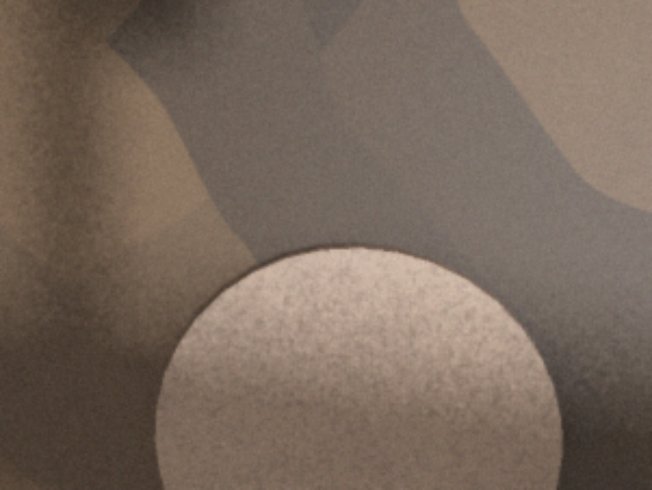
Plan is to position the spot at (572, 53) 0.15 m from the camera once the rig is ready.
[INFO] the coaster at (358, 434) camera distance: 0.195 m.
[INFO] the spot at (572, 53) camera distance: 0.173 m.
